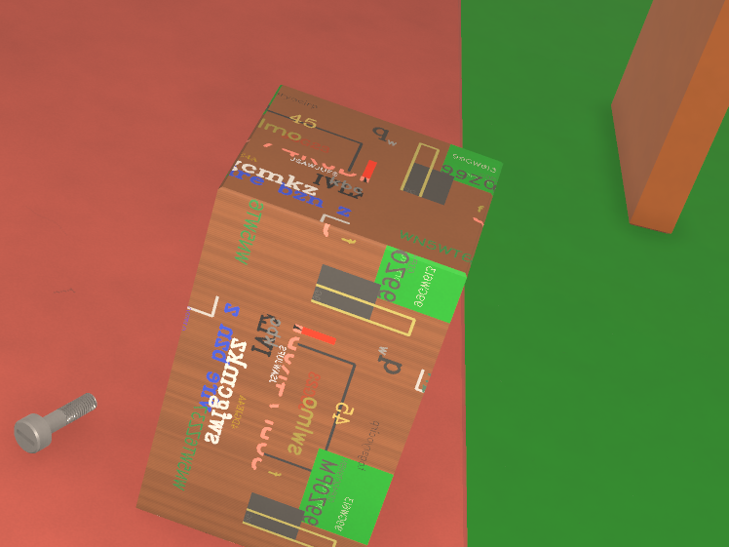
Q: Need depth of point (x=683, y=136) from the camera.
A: 232.8 centimeters
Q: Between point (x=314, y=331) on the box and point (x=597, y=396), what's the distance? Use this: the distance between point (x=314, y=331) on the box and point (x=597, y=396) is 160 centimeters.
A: 160 centimeters
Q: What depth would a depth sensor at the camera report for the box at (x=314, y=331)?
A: 47 centimeters
